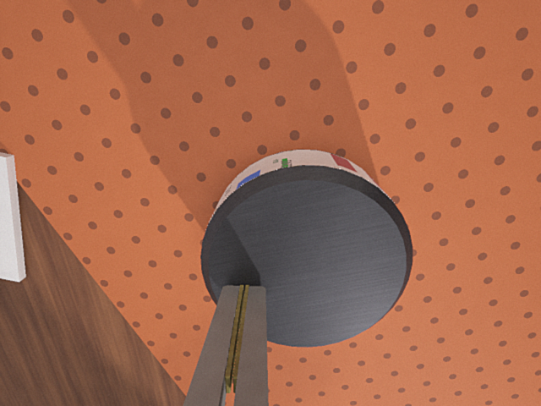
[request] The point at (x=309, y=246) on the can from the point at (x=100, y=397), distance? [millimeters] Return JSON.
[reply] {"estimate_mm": 194}
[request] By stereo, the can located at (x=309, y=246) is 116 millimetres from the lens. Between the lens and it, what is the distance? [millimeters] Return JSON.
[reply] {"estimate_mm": 116}
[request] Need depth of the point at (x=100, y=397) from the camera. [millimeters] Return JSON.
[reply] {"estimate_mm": 206}
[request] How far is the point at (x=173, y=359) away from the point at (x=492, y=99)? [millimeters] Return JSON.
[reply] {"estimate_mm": 214}
